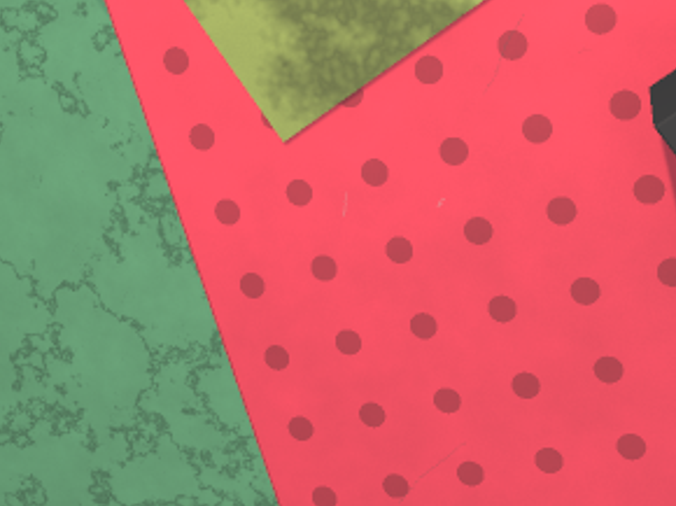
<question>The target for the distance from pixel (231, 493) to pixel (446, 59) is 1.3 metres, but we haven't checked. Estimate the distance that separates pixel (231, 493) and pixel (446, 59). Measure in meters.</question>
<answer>1.239 metres</answer>
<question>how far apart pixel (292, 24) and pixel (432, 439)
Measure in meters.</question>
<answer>0.17 metres</answer>
